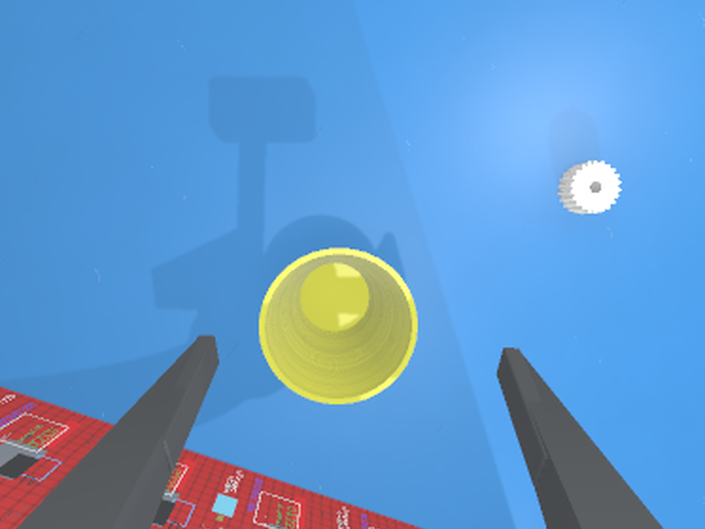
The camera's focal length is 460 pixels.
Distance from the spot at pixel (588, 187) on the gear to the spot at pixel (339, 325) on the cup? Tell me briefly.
approx 205 millimeters
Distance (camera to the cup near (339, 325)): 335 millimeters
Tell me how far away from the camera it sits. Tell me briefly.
That's given as 335 millimeters.
